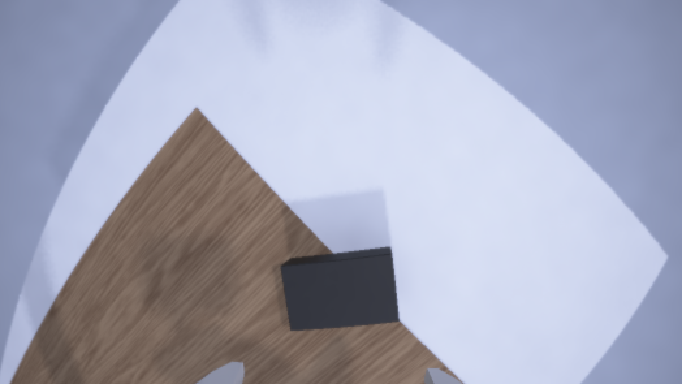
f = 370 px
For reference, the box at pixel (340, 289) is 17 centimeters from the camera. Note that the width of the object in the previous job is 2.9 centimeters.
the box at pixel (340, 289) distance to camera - 17 centimeters.
